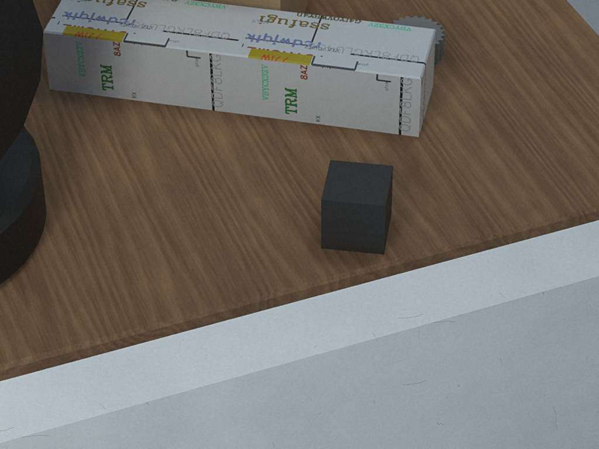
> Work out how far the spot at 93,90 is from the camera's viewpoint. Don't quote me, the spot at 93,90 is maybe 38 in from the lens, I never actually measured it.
35.9 in
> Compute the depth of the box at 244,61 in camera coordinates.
34.6 in
